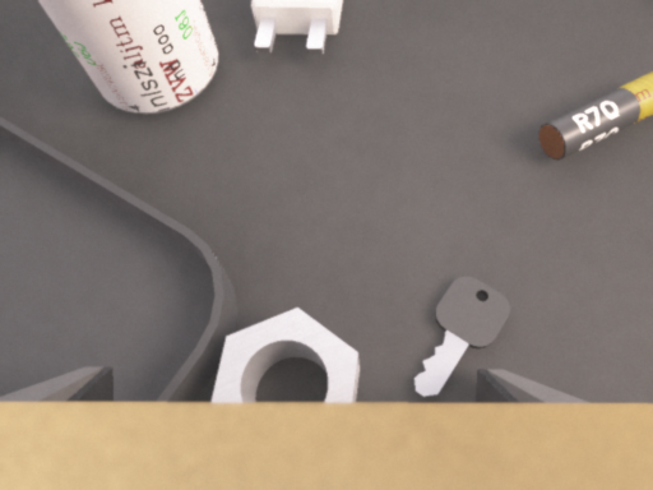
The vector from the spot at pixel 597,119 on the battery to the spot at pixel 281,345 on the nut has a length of 13.4 cm.
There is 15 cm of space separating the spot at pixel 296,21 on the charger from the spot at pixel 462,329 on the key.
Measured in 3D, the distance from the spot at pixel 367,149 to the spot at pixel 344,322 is 7.1 cm.
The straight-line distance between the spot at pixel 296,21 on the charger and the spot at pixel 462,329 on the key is 15 cm.
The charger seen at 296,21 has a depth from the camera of 22.5 cm.
